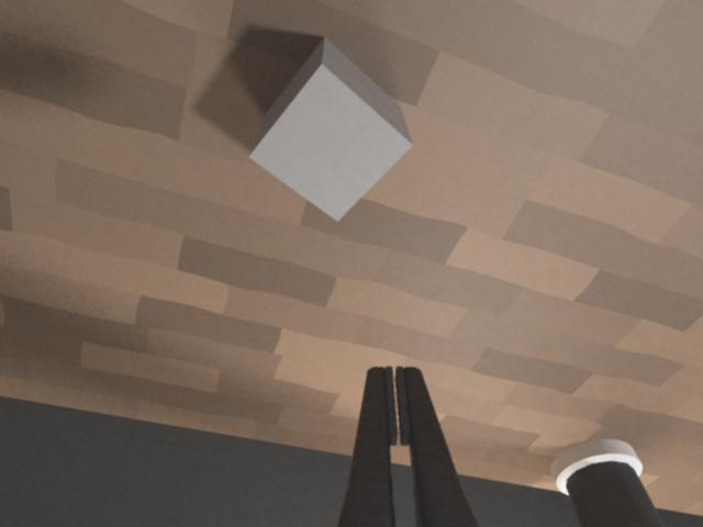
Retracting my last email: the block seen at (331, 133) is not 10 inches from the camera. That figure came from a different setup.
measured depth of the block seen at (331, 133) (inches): 9
